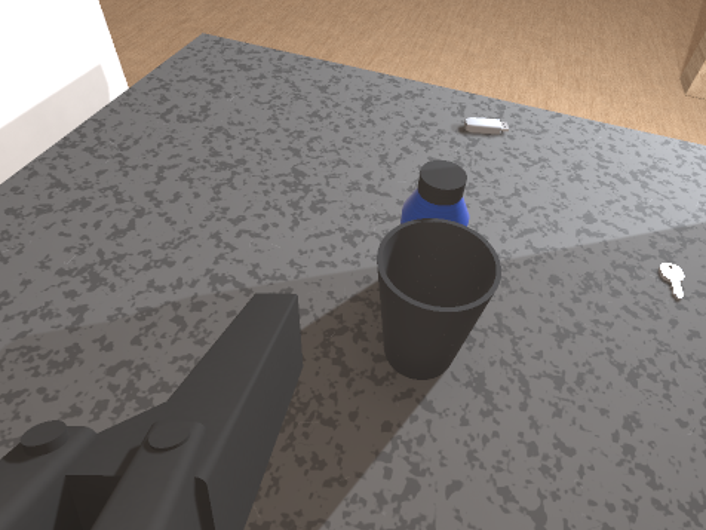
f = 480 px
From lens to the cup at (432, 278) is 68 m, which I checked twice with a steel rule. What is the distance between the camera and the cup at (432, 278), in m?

Roughly 0.319 m. The 68 m figure must have the wrong number or unit.

